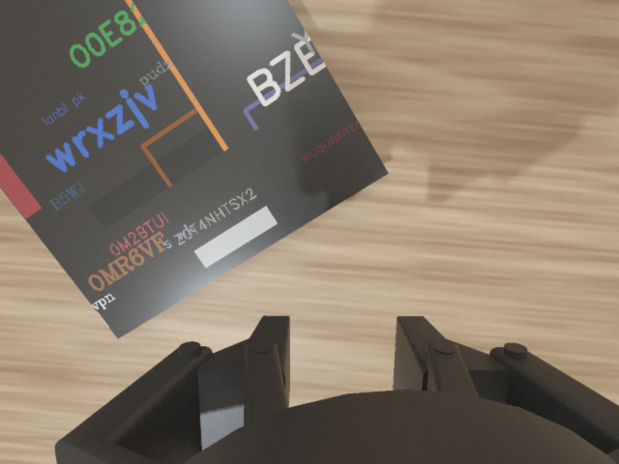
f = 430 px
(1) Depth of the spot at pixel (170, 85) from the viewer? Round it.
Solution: Approx. 17cm
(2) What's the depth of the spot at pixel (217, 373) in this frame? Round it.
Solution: Approx. 9cm
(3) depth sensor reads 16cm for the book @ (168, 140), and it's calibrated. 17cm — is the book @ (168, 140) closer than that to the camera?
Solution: Yes
